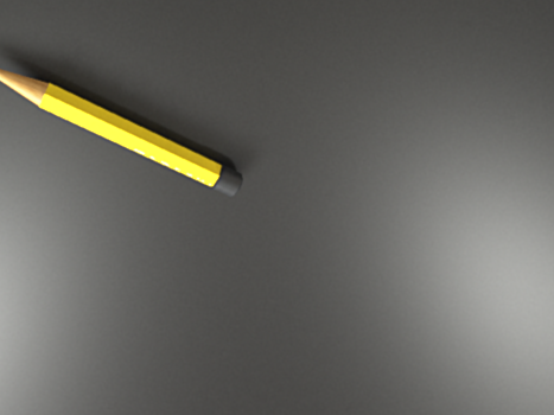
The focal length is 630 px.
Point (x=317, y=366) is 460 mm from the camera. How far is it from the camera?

It's 460 mm away.

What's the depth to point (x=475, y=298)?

The depth is 439 mm.

